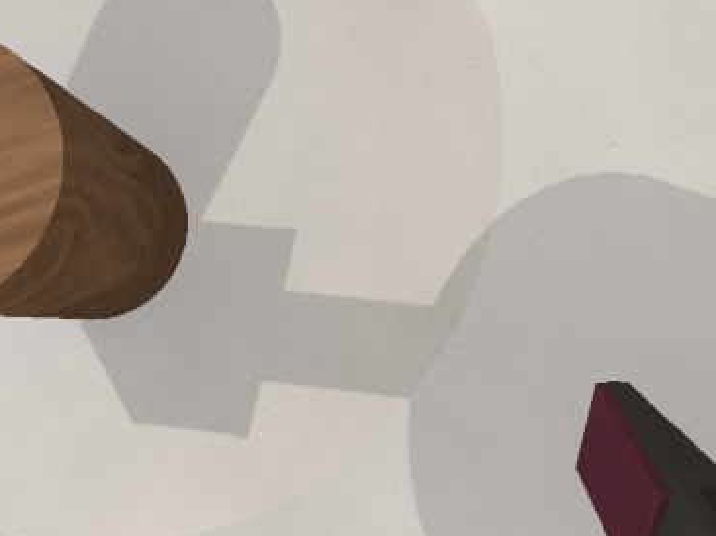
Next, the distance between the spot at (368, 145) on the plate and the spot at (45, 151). 2.8 in.
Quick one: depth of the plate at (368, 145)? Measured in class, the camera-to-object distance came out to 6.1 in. 6.1 in.
